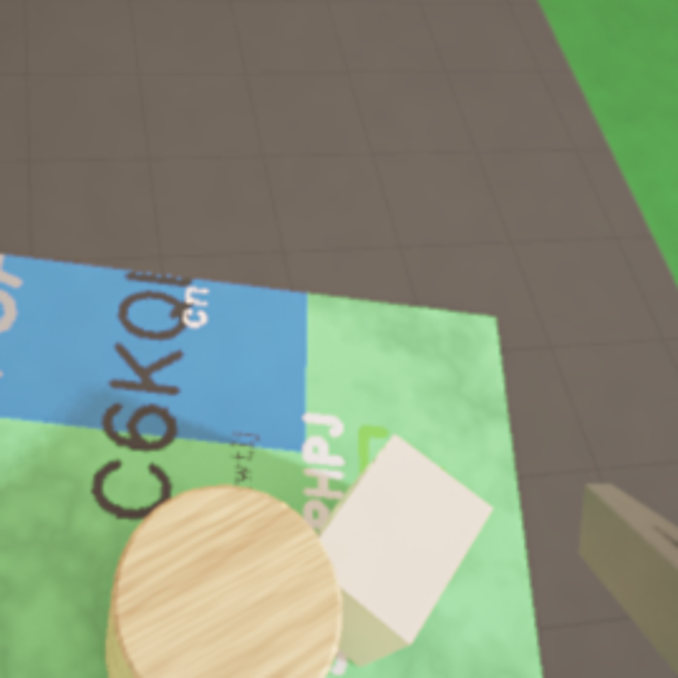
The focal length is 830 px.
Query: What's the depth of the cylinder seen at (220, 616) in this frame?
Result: Approximately 18.2 cm.
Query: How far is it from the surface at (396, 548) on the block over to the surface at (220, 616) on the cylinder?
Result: Approximately 6.1 cm.
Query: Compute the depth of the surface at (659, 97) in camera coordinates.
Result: Approximately 186.2 cm.
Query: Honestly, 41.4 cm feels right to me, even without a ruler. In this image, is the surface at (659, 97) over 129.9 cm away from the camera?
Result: Yes.
